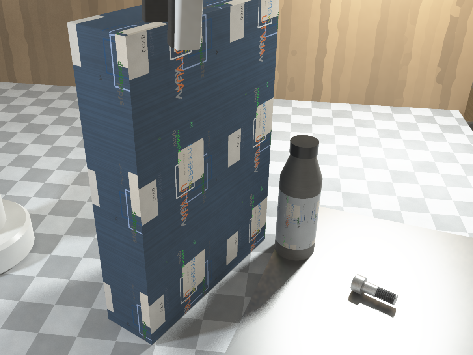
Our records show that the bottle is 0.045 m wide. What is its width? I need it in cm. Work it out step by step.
True size = 4.5 cm (your figure)
So the width is 4.5 cm.
